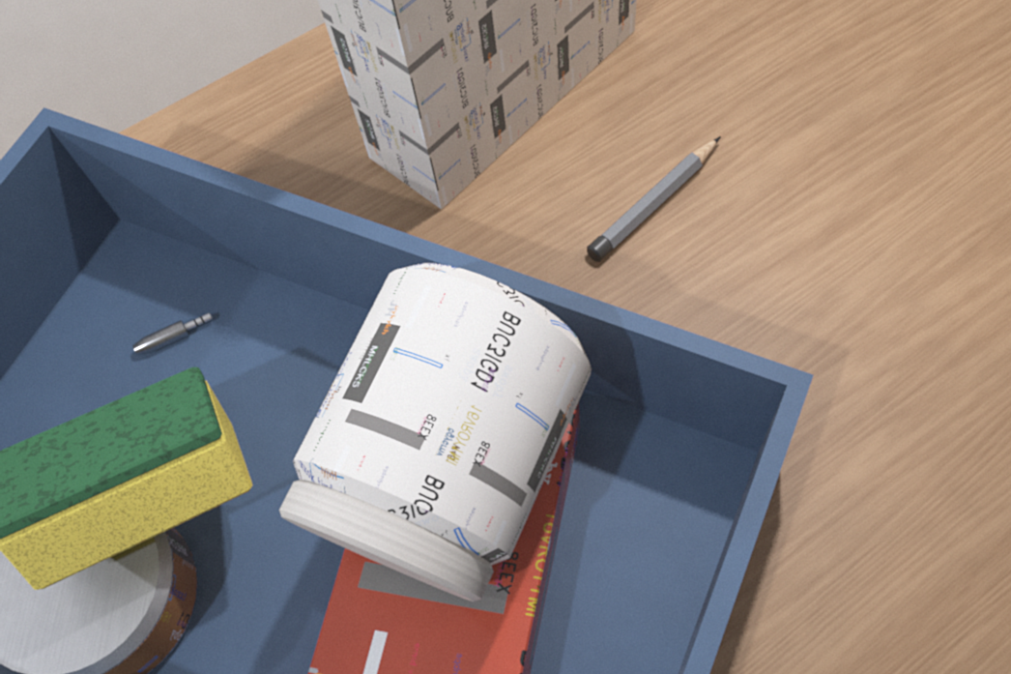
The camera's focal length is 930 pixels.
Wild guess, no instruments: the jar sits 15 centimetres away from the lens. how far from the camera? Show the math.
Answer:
Actual size ~ 8.3 cm
Opposite edges: (337, 377), (547, 470)
Size in the image = sqrt((547 - 337)**2 + (470 - 377)**2) = 230 px
Distance = focal length * actual size / size in the image = 930 * 8.3 / 230 = 33.6 cm
